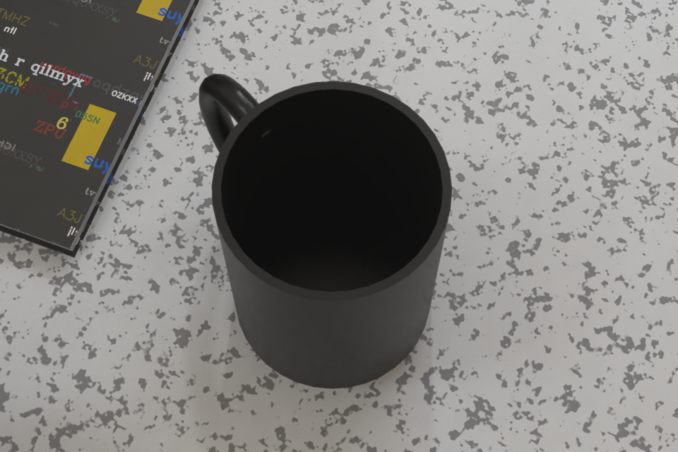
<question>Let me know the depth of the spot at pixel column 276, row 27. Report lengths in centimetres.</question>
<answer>Around 55.3 cm</answer>
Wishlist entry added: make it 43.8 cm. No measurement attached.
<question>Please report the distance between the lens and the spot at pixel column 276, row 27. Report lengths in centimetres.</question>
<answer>Around 55.3 cm</answer>
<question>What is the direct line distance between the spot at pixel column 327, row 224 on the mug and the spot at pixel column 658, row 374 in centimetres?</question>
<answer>Around 14 cm</answer>
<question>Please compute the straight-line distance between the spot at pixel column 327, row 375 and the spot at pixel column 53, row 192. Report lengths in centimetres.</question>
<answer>Around 13.3 cm</answer>
